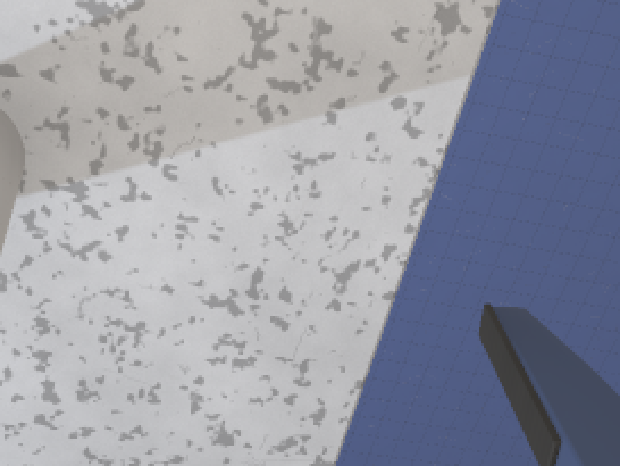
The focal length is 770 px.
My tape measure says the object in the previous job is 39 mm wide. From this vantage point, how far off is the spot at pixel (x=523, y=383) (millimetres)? The spot at pixel (x=523, y=383) sits 116 mm from the camera.
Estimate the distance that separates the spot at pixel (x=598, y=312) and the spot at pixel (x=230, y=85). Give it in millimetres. Taking depth into account, the spot at pixel (x=598, y=312) and the spot at pixel (x=230, y=85) are 1381 mm apart.
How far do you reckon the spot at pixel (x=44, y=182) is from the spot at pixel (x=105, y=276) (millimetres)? Taking depth into account, the spot at pixel (x=44, y=182) and the spot at pixel (x=105, y=276) are 46 mm apart.
